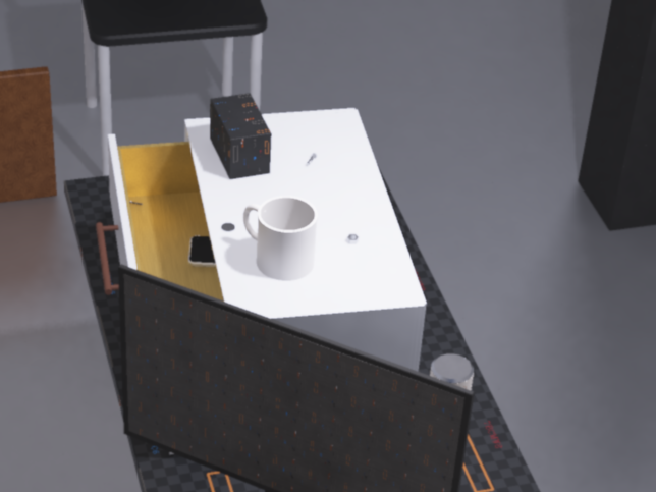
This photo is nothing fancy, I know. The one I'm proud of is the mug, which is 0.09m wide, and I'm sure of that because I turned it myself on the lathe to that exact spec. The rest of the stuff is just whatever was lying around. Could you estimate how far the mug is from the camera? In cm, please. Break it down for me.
Actual size = 9.0 cm (as stated)
Endpoints: (254, 238), (315, 238)
Apparent size = 315 − 254 = 61 px
Focal length ≈ 1690 px
Depth = focal length × actual size / apparent size = 1690 × 9.0 / 61 = 249.3 cm
